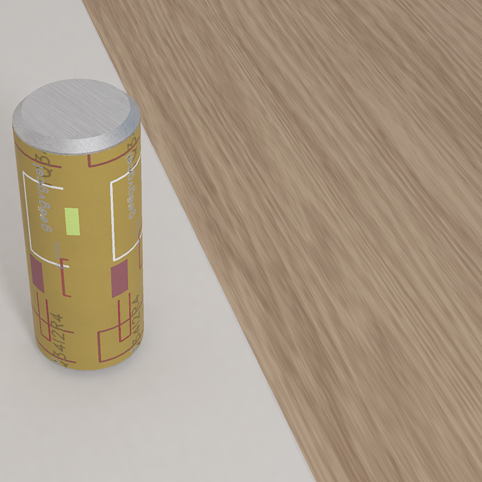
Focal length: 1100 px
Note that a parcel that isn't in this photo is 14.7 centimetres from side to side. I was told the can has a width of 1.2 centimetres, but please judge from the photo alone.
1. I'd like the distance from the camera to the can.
45.9 centimetres
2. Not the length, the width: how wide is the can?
5.1 centimetres
